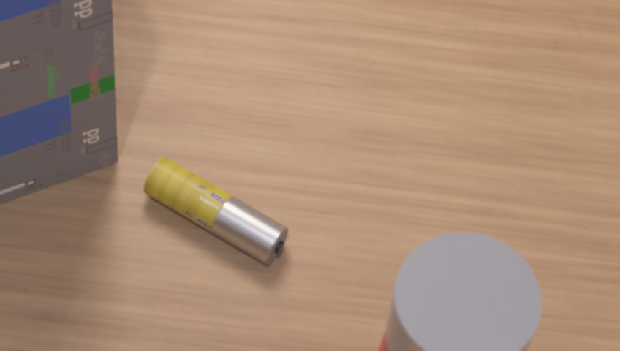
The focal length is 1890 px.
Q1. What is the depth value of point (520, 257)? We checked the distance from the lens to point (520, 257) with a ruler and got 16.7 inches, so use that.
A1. 16.7 inches

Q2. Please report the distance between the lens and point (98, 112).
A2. 26.8 inches

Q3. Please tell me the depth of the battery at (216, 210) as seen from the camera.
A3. 27.4 inches

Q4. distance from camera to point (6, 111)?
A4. 25.8 inches

